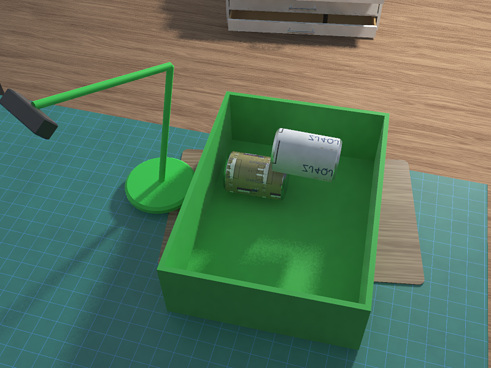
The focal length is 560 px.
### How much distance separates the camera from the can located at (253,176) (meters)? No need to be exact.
0.98

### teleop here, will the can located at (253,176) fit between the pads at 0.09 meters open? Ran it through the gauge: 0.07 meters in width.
Yep

